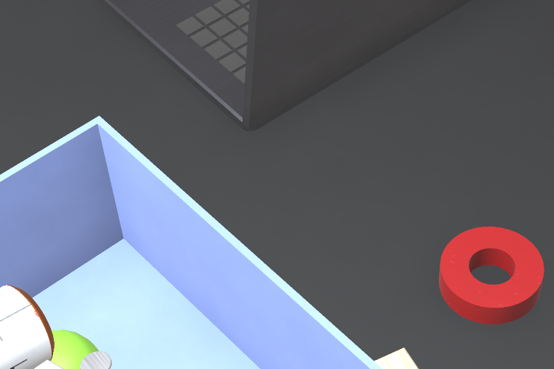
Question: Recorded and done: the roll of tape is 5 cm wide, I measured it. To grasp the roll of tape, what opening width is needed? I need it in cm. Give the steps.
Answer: True span ≈ 5.0 cm (from the question)
There's nothing to calculate: the width is 5.0 cm.
